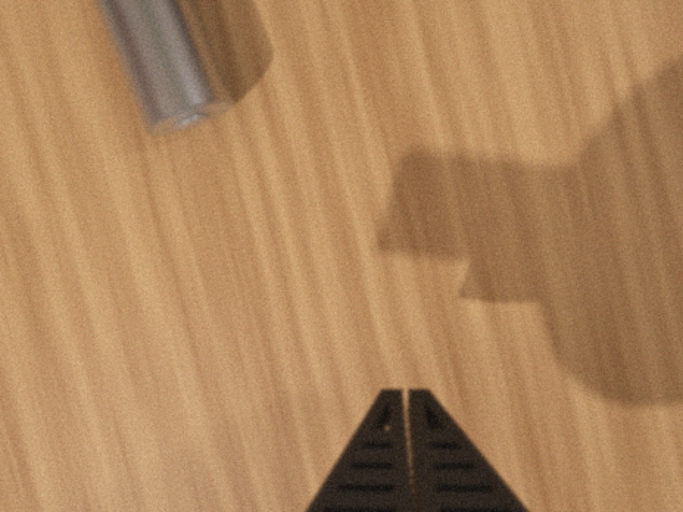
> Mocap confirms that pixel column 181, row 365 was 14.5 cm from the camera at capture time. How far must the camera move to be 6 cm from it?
That comes to 8.5 cm.
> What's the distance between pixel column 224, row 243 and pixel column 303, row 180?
It comes to 2.2 cm.
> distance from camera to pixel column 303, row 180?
Depth: 13.5 cm.
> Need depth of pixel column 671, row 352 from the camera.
The camera is 12.8 cm from pixel column 671, row 352.
